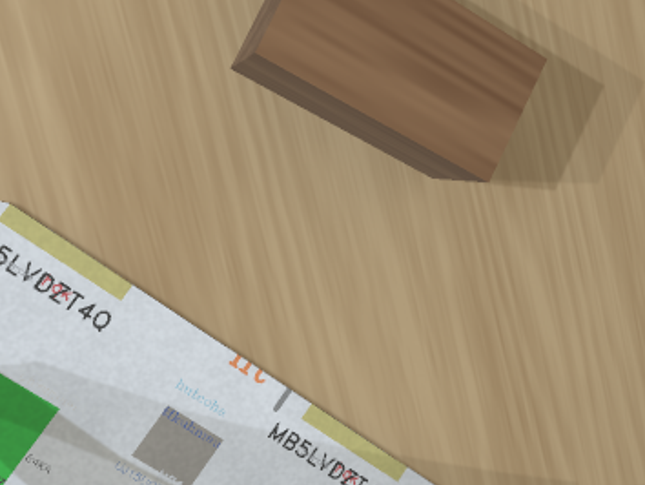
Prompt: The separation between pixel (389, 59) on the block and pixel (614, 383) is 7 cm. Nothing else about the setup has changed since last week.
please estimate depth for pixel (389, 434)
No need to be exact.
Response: 13 cm

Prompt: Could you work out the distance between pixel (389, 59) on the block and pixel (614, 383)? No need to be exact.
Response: 7 cm

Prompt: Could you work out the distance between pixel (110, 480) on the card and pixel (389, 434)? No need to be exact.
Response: 4 cm

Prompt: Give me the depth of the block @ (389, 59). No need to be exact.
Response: 11 cm

